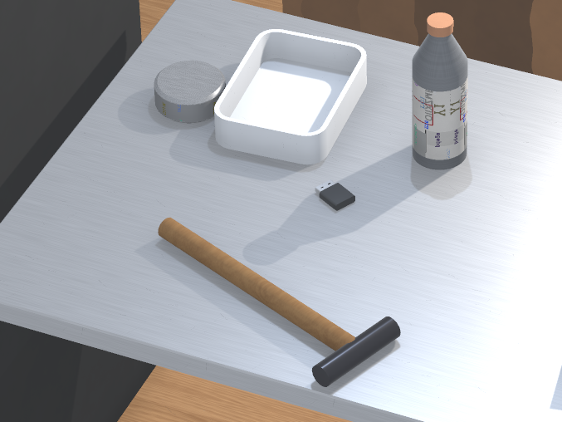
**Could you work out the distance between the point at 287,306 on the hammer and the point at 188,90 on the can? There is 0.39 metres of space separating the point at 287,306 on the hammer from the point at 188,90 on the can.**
0.39 metres.

